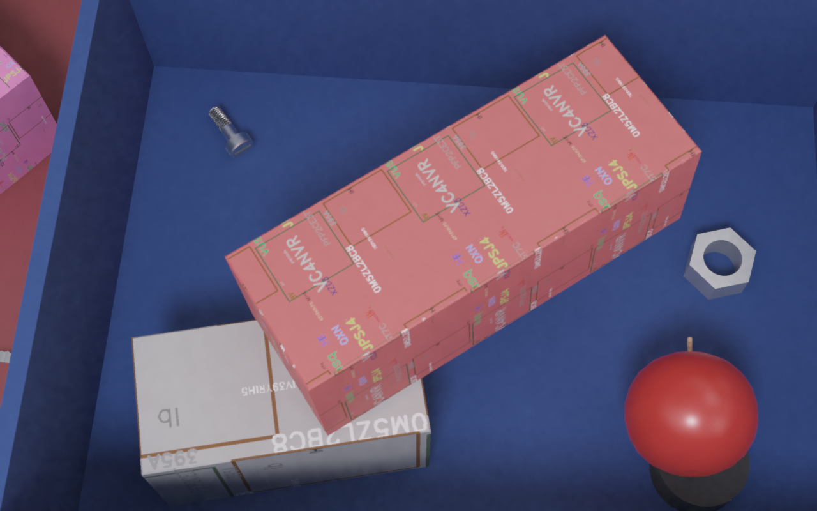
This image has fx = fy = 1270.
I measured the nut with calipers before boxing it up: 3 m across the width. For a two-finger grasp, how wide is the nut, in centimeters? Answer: I think there's been a mix-up: it looks like 3 cm, not 3 m.
